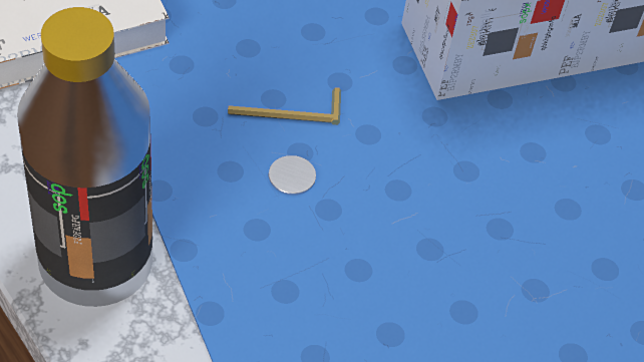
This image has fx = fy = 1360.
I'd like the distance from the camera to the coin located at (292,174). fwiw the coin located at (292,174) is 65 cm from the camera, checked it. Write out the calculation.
Depth ≈ 65.0 cm (given)
There's nothing to calculate: the depth is 65.0 cm.
